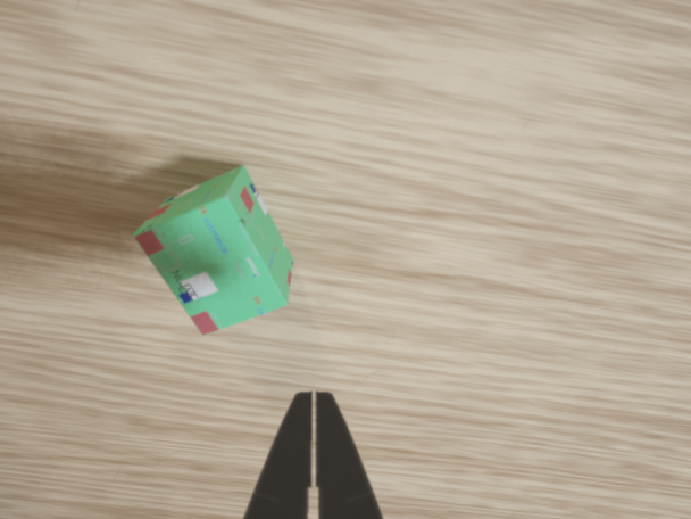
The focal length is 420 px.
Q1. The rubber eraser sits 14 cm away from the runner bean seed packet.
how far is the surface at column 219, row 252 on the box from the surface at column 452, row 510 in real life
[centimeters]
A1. 32.3 cm

